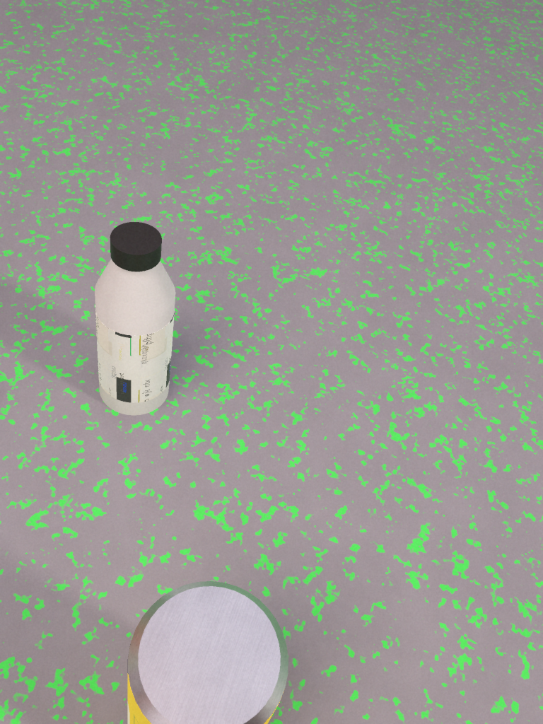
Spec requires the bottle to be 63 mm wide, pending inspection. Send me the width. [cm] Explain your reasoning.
Depth: about 44.9 cm
Edge pixels: (96, 318), (173, 318)
Size in the image = 173 - 96 = 77 px
Focal length: about 710 px
Real size = depth * size in the image / focal length = 44.9 * 77 / 710 = 4.9 cm
